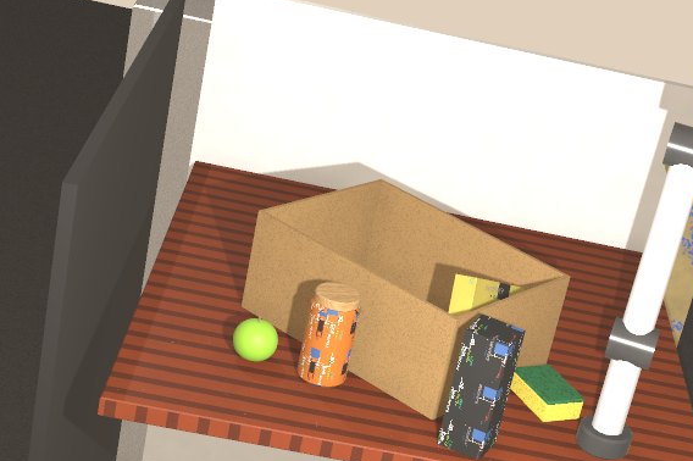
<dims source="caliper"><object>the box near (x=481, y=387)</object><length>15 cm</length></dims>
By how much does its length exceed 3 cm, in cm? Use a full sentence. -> That would be 12 cm.
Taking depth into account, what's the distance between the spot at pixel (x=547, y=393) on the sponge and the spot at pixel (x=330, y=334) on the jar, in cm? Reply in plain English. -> Straight-line distance, the spot at pixel (x=547, y=393) on the sponge to the spot at pixel (x=330, y=334) on the jar: 26 cm.
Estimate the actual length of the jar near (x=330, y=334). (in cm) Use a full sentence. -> The longest visible dimension of the jar near (x=330, y=334) is 12 cm.
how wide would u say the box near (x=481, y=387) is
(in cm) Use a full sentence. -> Measured across, the box near (x=481, y=387) comes to 6 cm.
